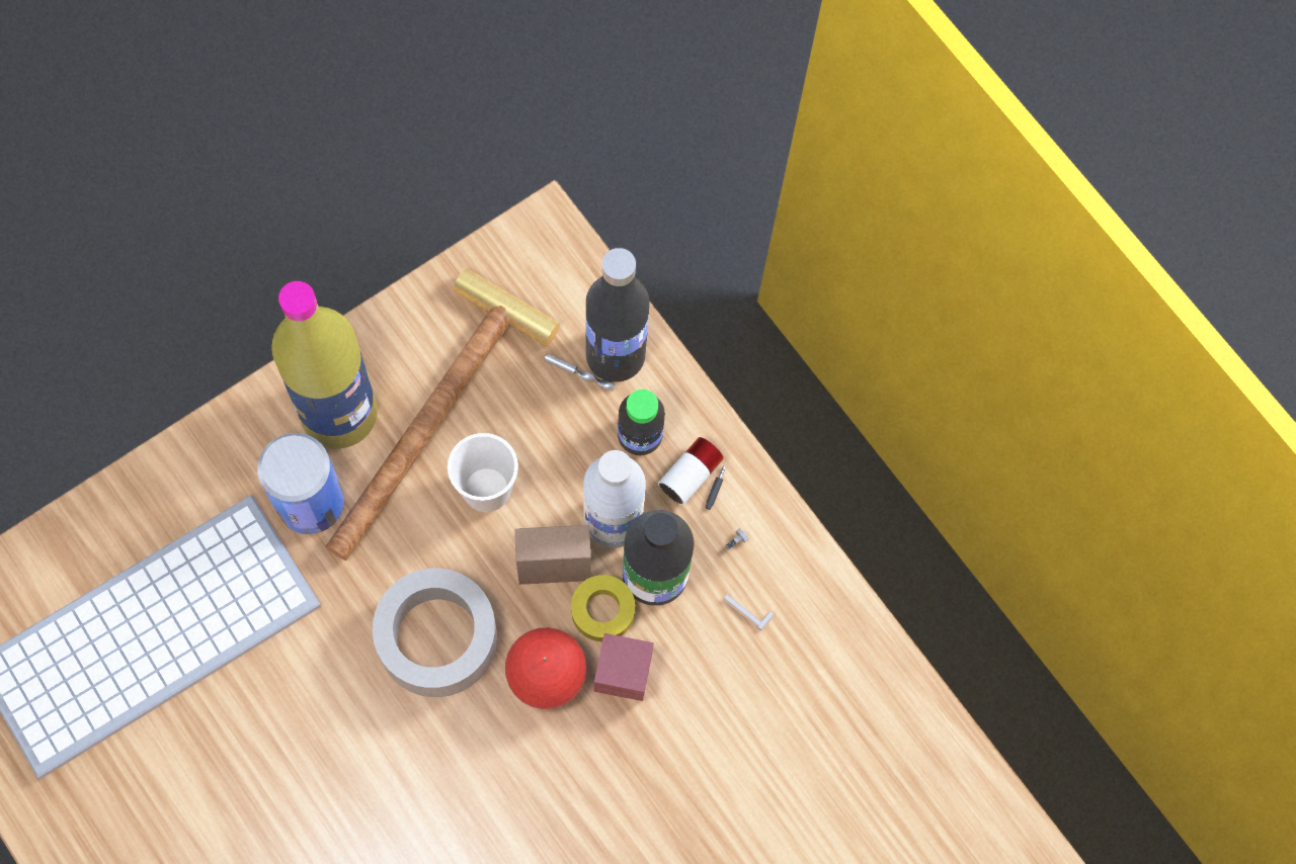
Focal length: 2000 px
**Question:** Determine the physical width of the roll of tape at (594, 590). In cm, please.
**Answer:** 6 cm

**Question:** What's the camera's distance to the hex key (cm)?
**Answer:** 192 cm

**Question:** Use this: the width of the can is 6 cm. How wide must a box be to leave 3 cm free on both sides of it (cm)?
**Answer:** 12 cm

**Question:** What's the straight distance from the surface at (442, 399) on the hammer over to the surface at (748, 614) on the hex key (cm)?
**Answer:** 34 cm

